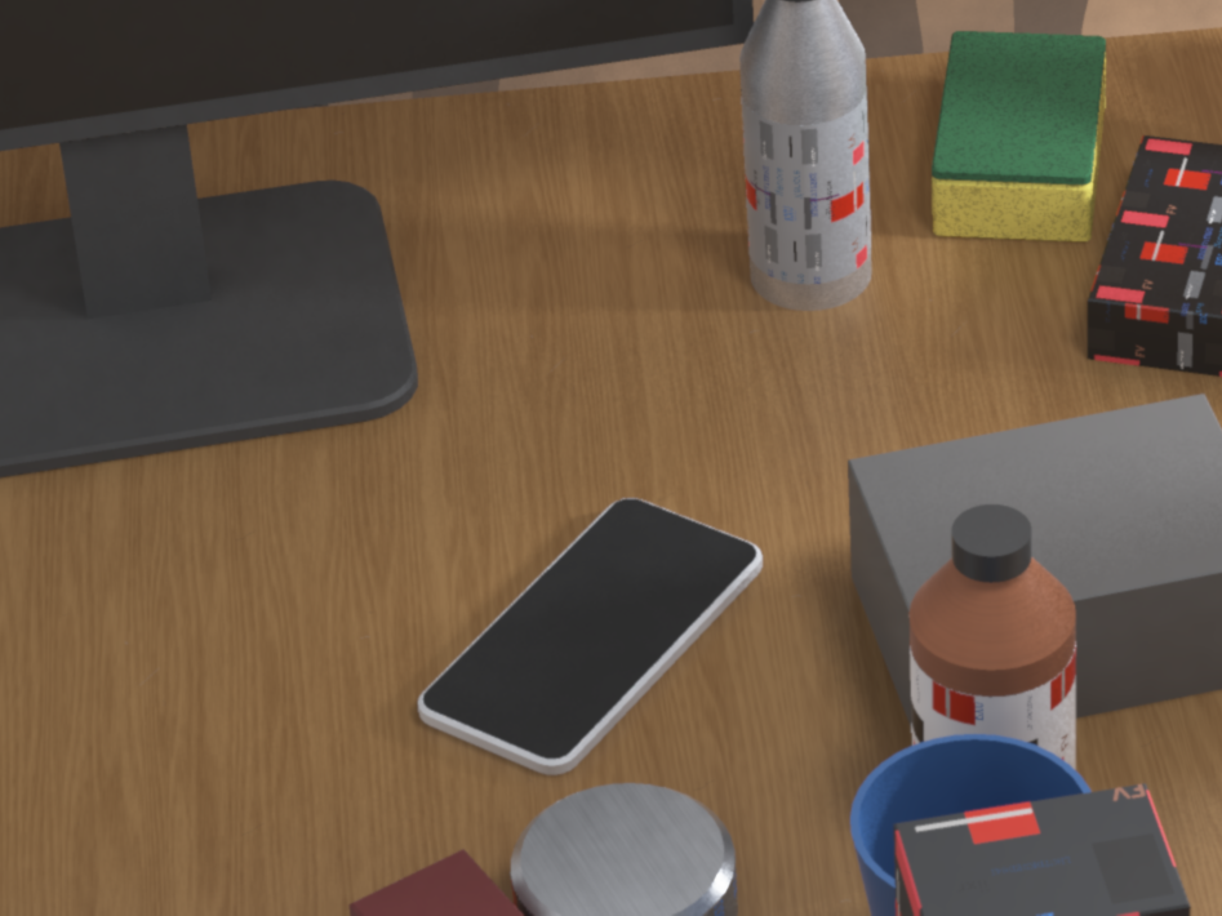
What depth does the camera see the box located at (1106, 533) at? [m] Around 1.88 meters.
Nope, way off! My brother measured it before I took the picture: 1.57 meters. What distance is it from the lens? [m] 1.57 meters.
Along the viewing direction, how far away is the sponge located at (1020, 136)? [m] That's 1.78 meters.
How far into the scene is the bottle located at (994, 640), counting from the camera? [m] The camera is 1.48 meters from the bottle located at (994, 640).
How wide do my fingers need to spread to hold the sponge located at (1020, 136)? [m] 0.06 meters wide.
